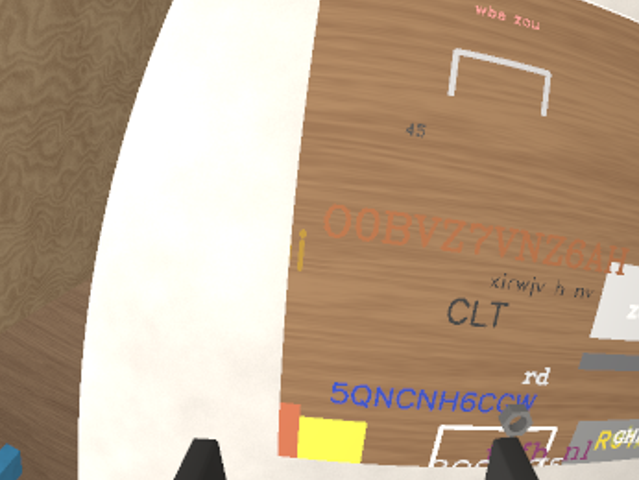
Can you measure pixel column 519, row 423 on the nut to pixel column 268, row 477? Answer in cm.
11.8 cm

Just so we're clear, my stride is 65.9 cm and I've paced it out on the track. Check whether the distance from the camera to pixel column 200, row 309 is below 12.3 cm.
No

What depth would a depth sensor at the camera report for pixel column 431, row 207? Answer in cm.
15.3 cm

